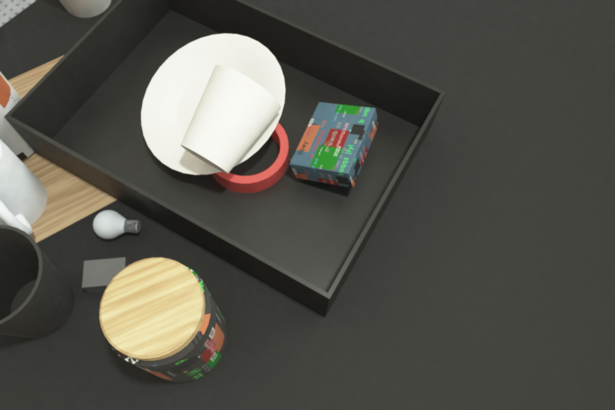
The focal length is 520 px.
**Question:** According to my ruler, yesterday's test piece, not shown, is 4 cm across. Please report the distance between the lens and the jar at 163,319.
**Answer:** 39.4 cm.

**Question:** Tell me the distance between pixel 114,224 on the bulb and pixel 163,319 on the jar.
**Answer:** 18.6 cm.

